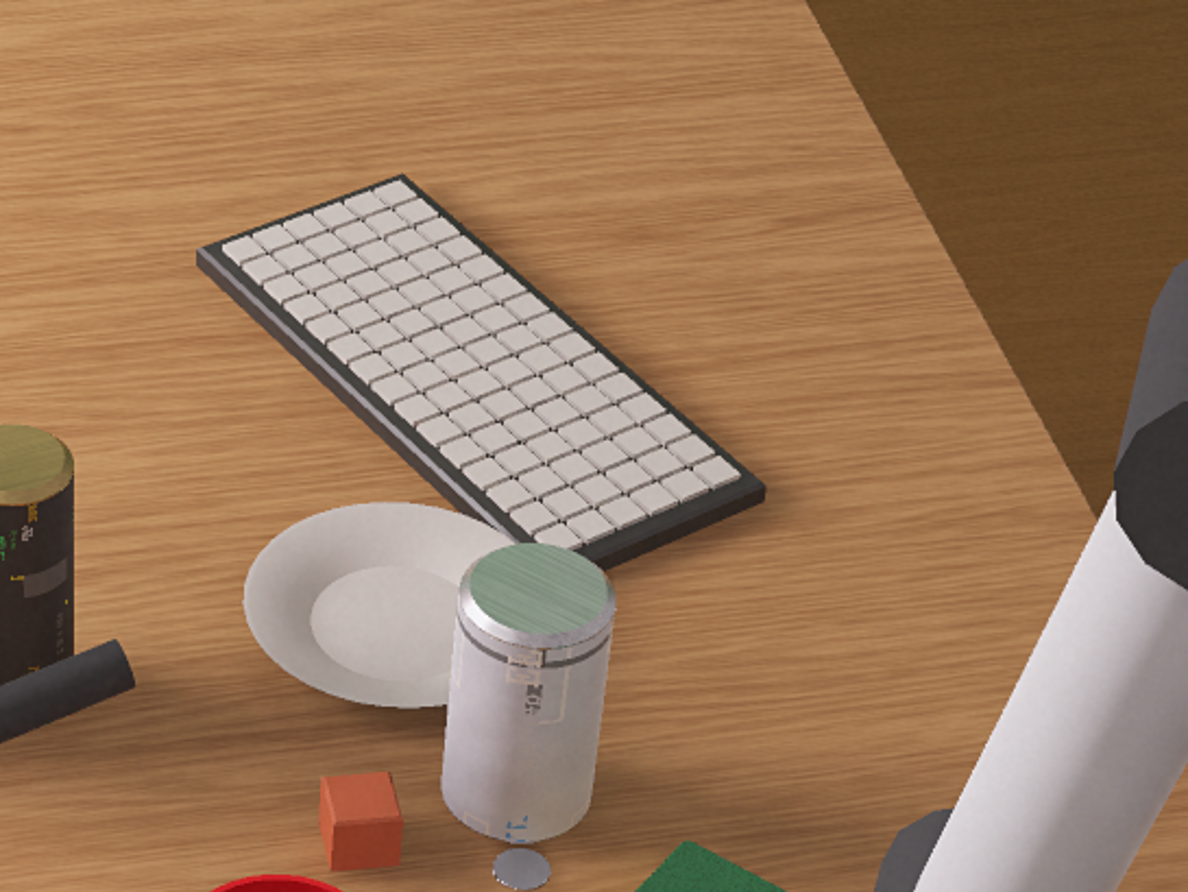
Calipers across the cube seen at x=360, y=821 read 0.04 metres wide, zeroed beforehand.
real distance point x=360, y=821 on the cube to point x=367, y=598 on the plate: 0.2 metres.
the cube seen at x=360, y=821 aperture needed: 0.04 metres.
